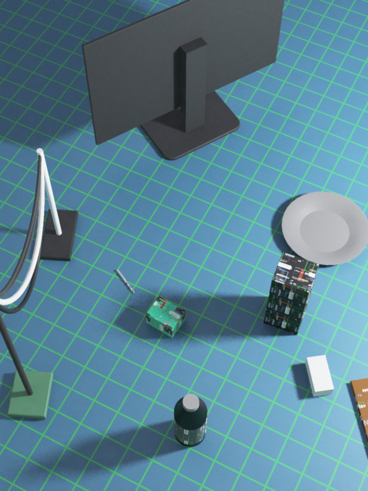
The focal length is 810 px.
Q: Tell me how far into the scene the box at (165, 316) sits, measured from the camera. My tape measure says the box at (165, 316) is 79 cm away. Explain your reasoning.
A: Depth ≈ 79.0 cm (as stated)
There's nothing to calculate: the depth is 79.0 cm.
